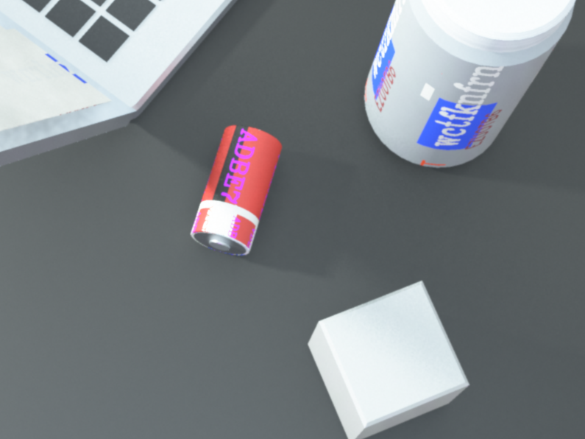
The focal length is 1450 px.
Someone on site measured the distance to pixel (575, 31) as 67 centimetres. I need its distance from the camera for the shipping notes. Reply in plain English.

According to the information above, 67 centimetres.

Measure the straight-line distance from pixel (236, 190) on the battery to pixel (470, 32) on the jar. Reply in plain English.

I get 14 centimetres.

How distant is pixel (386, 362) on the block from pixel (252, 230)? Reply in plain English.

8 centimetres

